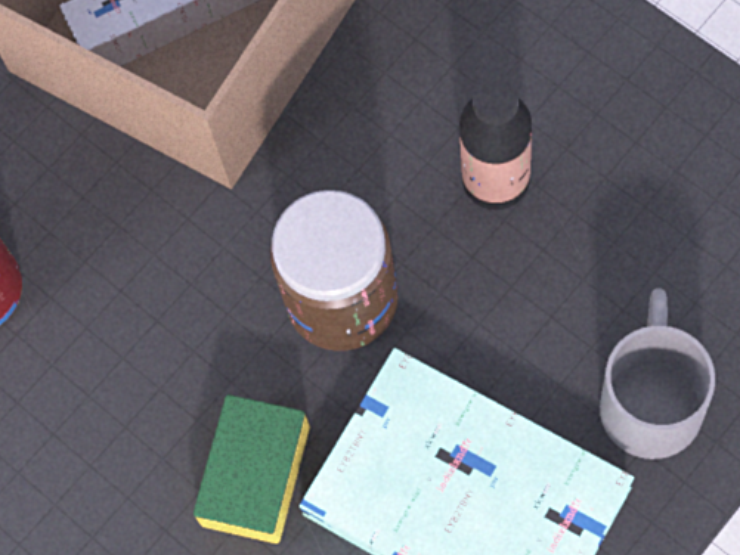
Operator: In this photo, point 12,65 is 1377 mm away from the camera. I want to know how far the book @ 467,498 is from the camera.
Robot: 1230 mm
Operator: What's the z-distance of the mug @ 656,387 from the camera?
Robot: 1274 mm
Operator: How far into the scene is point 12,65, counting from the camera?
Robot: 1377 mm
